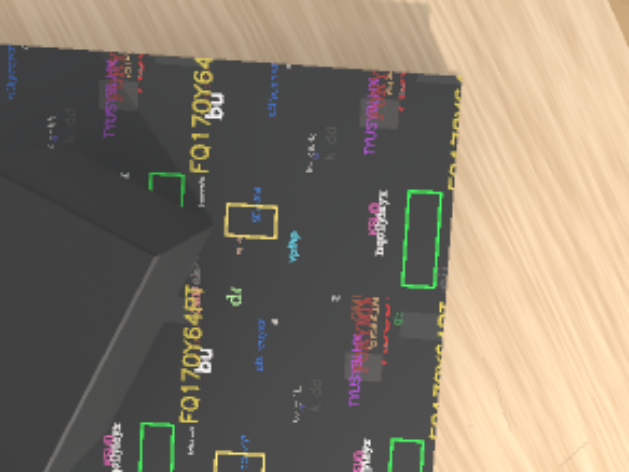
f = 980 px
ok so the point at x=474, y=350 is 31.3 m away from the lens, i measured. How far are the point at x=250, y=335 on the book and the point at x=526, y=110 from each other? 11.1 cm.
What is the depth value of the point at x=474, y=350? 31.3 m can't be right. It looks like about 31.3 cm.
